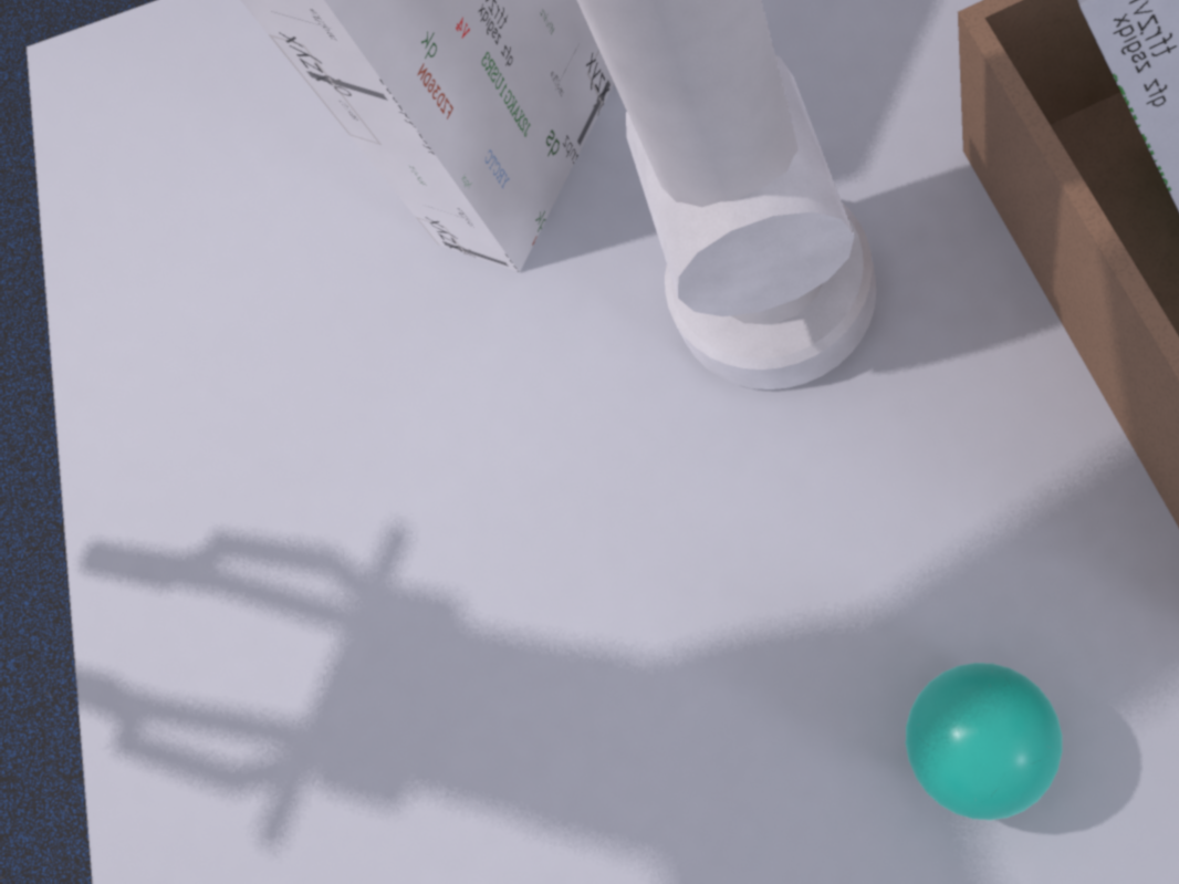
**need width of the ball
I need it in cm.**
6.4

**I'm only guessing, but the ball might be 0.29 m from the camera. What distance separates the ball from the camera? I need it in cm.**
56.5

